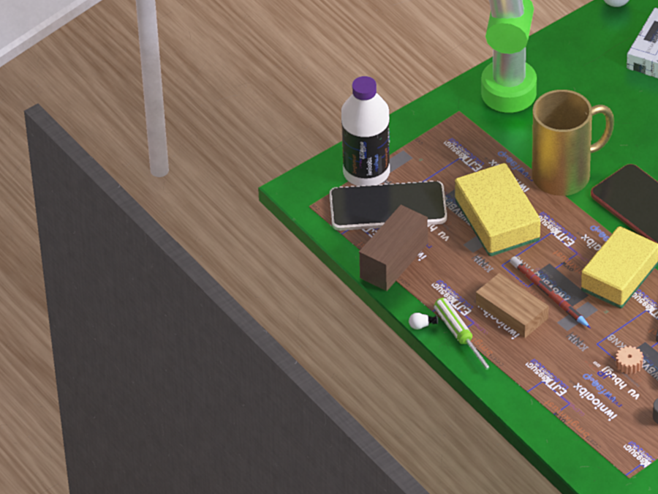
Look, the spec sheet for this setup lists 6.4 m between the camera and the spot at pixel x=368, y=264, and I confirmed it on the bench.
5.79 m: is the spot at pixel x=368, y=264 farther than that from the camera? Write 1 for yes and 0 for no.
1

